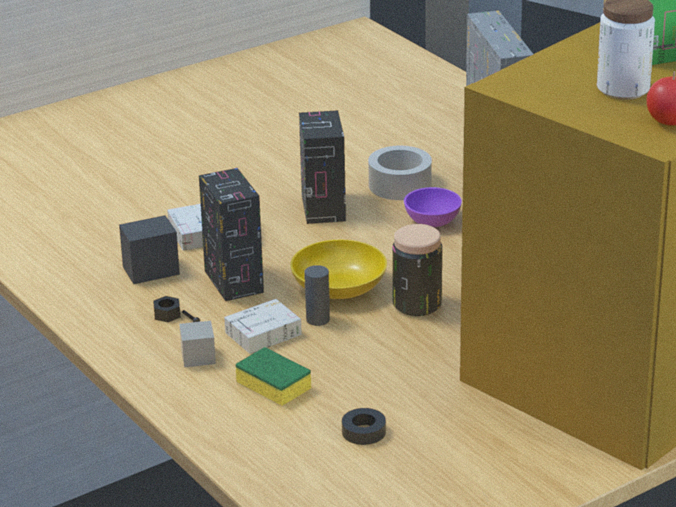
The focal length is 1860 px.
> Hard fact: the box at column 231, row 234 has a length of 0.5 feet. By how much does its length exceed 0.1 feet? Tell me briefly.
That would be 0.4 feet.
